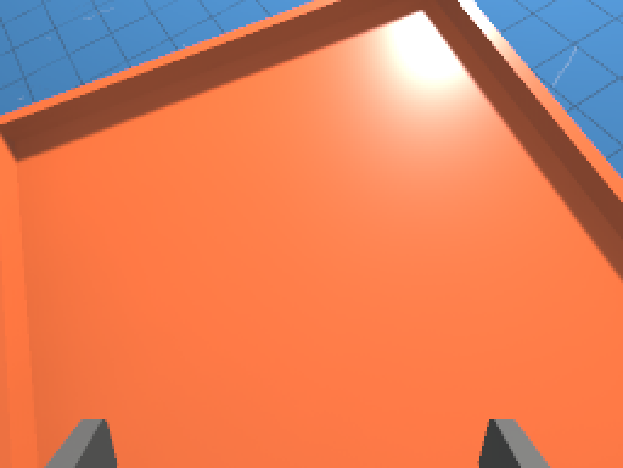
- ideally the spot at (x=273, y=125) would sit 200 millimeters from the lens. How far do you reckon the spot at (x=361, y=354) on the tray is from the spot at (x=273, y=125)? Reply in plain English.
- Estimated: 108 millimeters.
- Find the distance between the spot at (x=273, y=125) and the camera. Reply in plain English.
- It's about 199 millimeters away.
